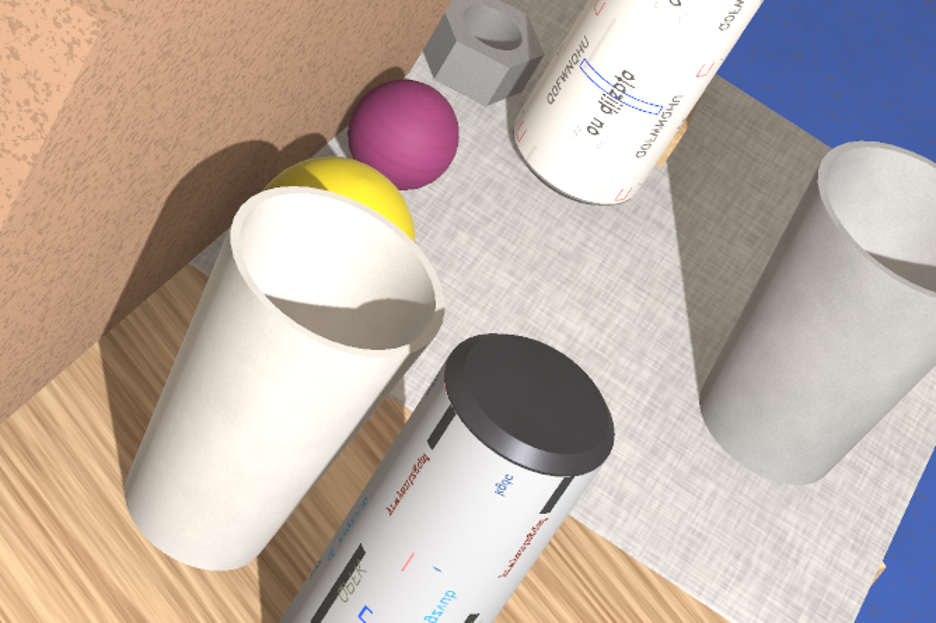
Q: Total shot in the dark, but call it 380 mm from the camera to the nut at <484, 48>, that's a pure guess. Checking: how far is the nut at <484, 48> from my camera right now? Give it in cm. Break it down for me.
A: Real size ≈ 4.0 cm
Endpoints: (437, 23), (531, 73)
Apparent size = √((531 − 437)² + (73 − 23)²) = 106 px
Focal length ≈ 3420 px
Distance = focal length × real size ÷ apparent size = 3420 × 4.0 ÷ 106 = 129.1 cm
